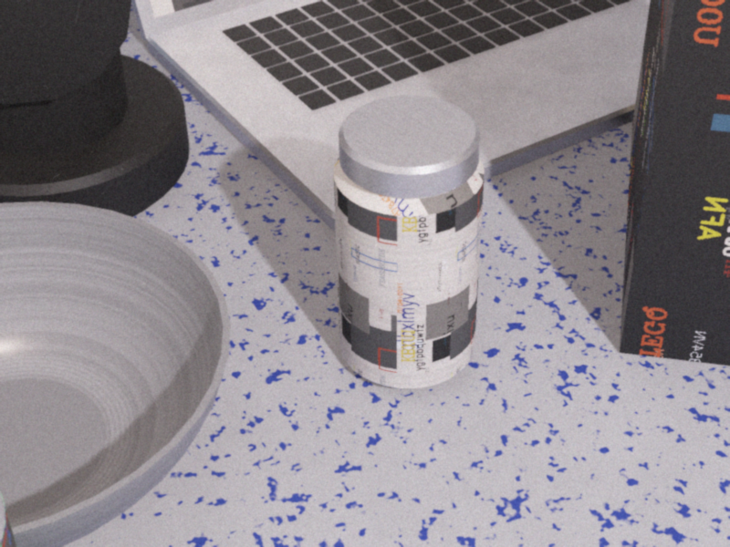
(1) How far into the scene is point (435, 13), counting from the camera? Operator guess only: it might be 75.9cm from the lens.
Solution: 80.2cm.
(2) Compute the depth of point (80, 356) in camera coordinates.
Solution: 56.4cm.
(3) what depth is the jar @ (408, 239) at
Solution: 49.6cm.
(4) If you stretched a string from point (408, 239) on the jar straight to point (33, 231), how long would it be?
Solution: 18.4cm.
